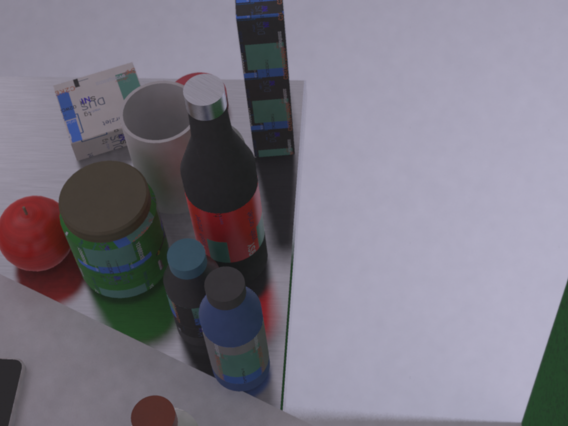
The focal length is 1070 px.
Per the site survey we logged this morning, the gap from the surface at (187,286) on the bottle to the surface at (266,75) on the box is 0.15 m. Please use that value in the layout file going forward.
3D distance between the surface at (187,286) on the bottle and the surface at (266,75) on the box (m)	0.15
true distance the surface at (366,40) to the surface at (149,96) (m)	1.01
